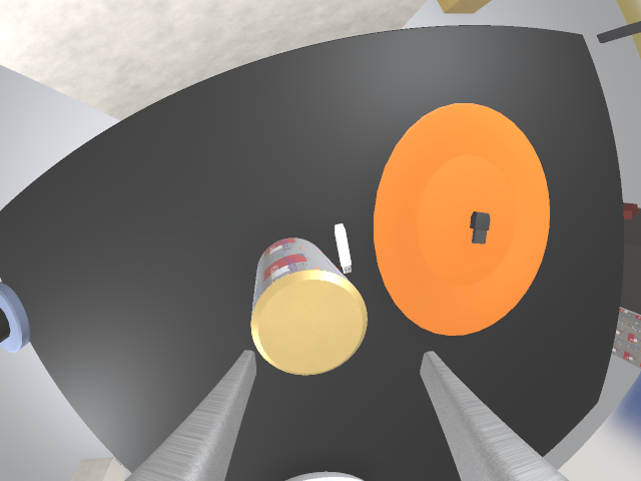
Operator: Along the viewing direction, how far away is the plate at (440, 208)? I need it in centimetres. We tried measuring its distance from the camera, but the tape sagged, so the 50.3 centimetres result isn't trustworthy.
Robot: 28.5 centimetres
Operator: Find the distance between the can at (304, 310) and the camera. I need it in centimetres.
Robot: 15.1 centimetres
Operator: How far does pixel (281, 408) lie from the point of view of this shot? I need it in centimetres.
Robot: 29.5 centimetres
